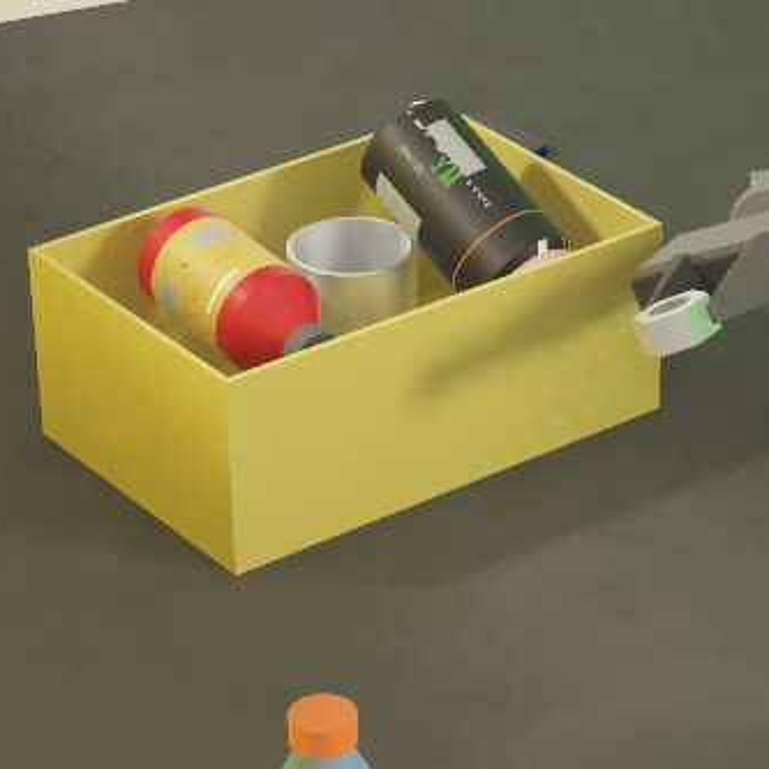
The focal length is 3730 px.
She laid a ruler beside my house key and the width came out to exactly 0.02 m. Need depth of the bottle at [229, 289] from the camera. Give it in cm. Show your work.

Actual size ≈ 6.1 cm
Endpoints: (202, 337), (269, 252)
Apparent size = √((269 − 202)² + (337 − 252)²) = 108 px
Distance = focal length × actual size / apparent size = 3730 × 6.1 / 108 = 210.7 cm
